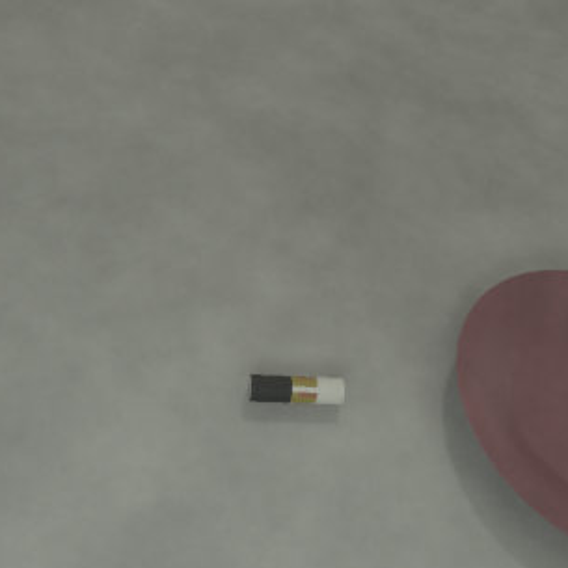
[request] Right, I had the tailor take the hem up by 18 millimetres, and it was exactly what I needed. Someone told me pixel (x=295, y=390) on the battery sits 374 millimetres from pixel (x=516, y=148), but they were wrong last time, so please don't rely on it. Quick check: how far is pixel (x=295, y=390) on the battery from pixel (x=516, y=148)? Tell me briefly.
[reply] It's about 308 millimetres.
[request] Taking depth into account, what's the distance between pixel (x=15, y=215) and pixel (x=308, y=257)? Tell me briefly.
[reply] It comes to 175 millimetres.
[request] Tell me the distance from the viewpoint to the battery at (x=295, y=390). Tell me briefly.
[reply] Depth: 338 millimetres.
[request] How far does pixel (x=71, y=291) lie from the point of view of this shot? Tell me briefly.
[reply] Pixel (x=71, y=291) sits about 366 millimetres away.
